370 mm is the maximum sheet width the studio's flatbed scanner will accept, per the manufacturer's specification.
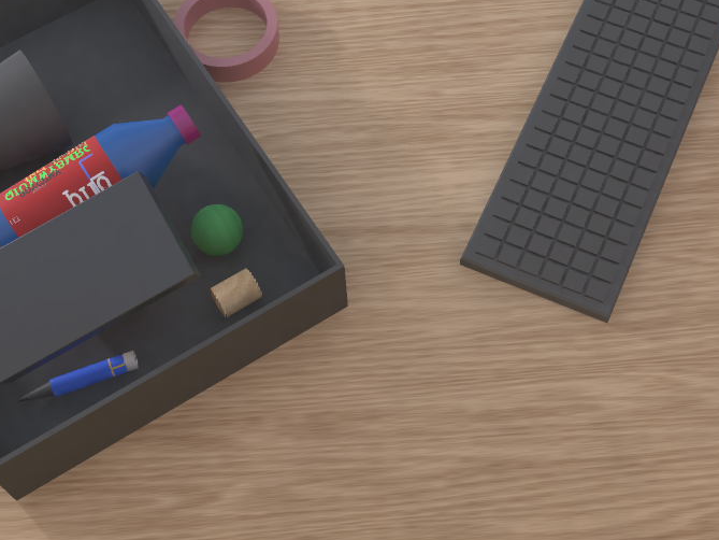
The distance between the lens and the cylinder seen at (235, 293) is 967 mm.
